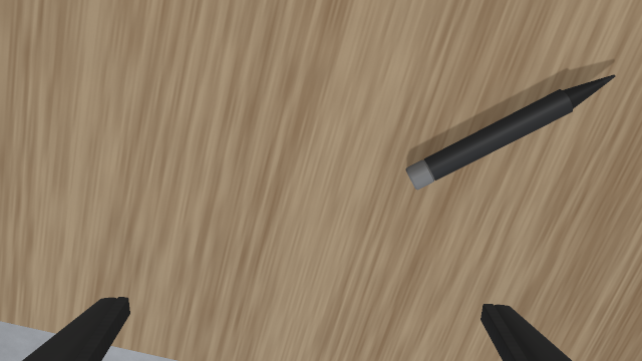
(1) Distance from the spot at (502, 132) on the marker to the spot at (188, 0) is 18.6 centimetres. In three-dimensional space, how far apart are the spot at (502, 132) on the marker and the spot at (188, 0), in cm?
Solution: 18.6 cm
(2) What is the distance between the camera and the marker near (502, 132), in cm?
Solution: approximately 26.8 cm
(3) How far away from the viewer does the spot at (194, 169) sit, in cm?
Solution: approximately 29 cm
